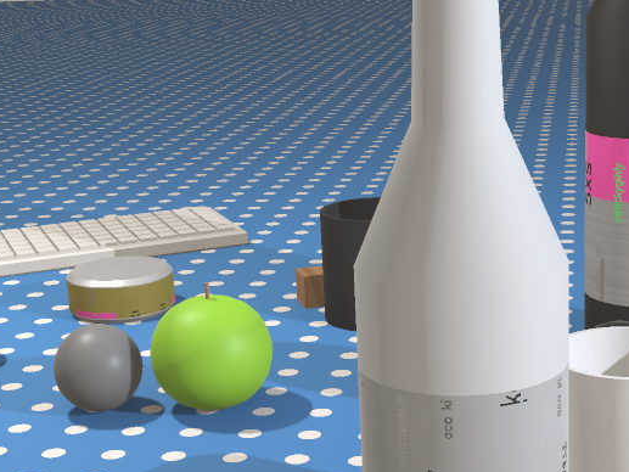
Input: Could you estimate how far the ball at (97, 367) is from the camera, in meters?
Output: Roughly 0.84 meters
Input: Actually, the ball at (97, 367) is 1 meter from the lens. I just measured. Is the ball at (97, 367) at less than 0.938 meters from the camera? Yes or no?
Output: No
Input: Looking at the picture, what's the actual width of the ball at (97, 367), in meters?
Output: Roughly 0.066 meters
